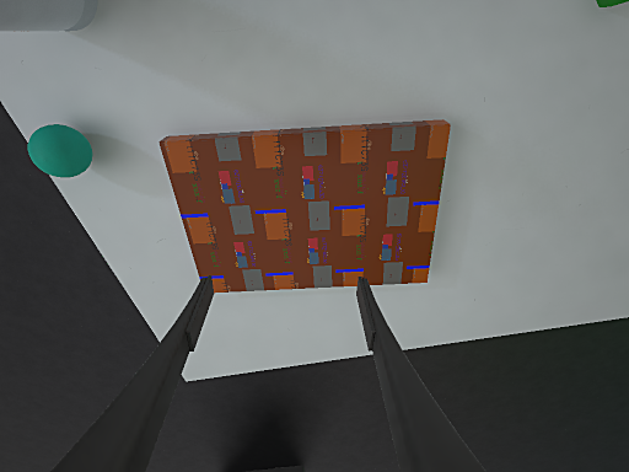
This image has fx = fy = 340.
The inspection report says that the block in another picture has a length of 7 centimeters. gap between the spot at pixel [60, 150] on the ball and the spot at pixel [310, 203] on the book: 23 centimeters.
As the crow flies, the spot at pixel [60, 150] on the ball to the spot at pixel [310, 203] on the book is 23 centimeters.
